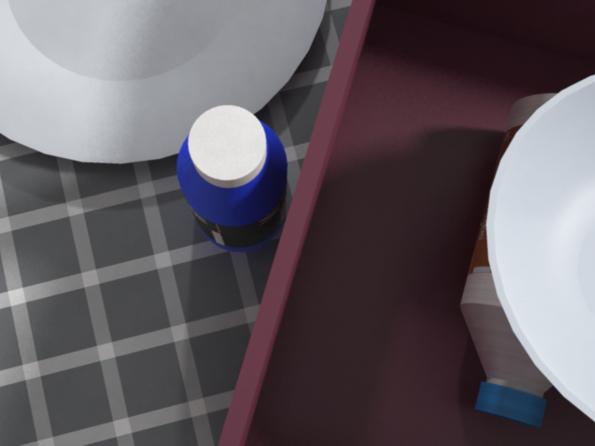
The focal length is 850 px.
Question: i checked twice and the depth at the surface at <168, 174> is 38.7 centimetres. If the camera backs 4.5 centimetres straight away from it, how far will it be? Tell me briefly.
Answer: It works out to 43.2 centimetres.

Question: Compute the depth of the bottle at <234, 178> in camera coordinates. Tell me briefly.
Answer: Depth: 27.9 centimetres.

